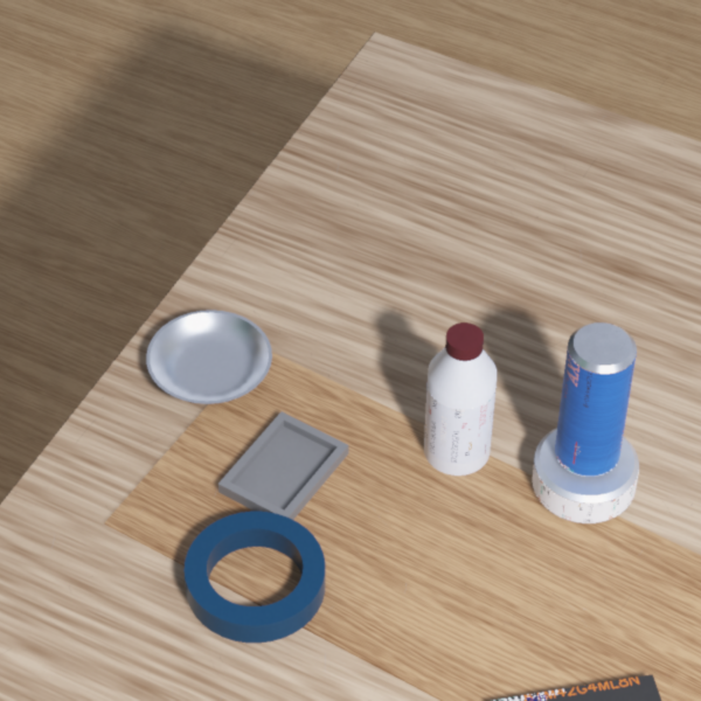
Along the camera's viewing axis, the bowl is 1.89 m out.
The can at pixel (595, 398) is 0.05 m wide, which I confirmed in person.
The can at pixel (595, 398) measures 0.05 m across.
